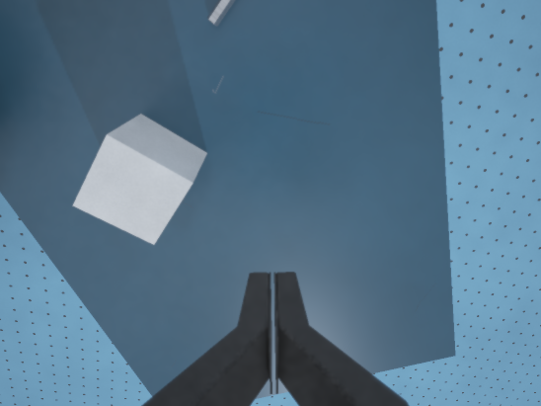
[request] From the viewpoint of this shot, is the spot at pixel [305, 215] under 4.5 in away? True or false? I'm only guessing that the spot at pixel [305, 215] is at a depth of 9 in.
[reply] false
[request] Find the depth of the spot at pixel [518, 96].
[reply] I'd say 5.5 in.
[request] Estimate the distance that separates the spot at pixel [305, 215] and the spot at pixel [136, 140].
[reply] 3.6 in or so.
